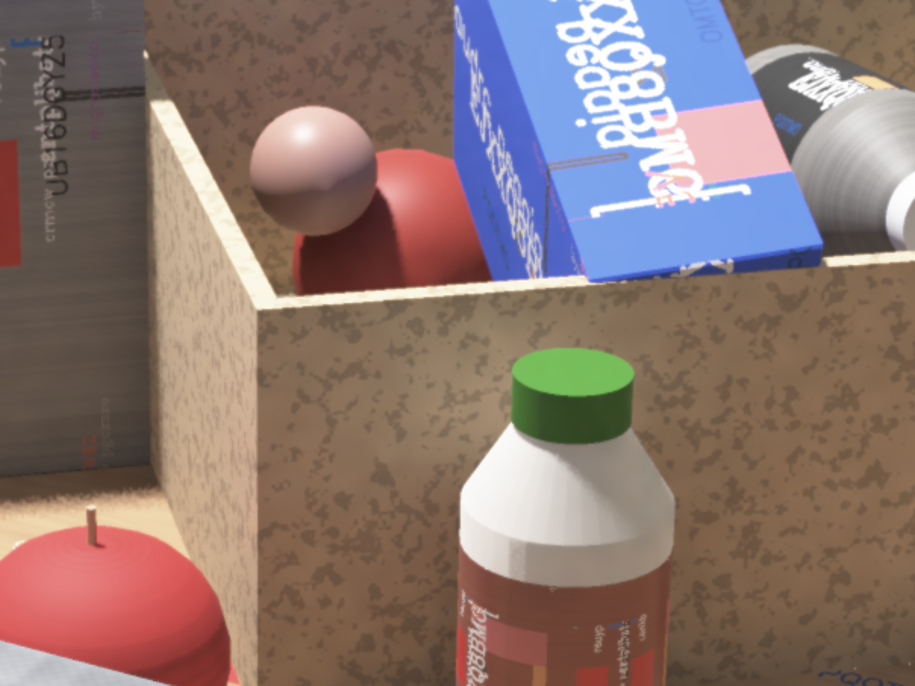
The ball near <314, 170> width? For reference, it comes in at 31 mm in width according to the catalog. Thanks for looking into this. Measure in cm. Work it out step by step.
Actual size = 3.1 cm (your figure)
No estimate is needed, so the answer is 3.1 cm.
